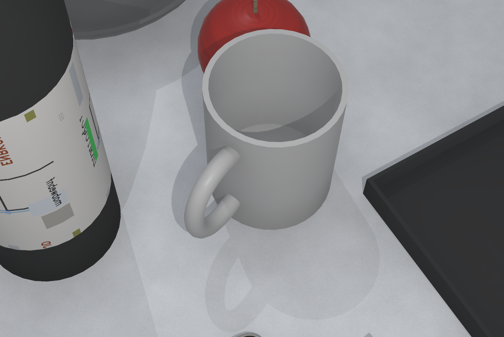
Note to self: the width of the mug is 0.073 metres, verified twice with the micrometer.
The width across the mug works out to 0.073 metres.
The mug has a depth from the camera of 0.498 metres.
